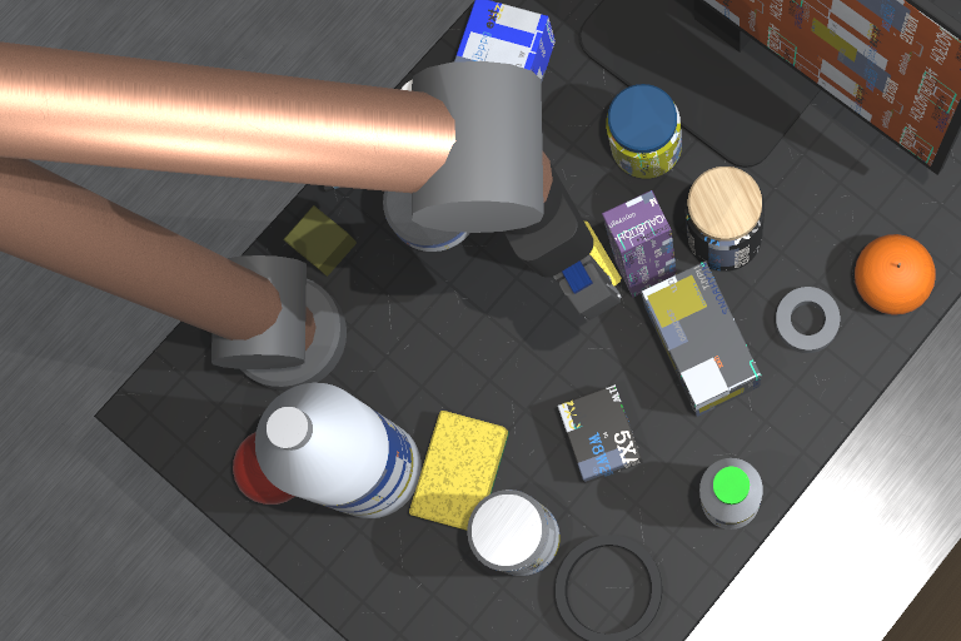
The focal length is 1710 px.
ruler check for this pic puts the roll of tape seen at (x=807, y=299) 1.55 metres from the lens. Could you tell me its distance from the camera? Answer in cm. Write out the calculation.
Depth ≈ 155.0 cm (your figure)
So the depth is 155.0 cm.
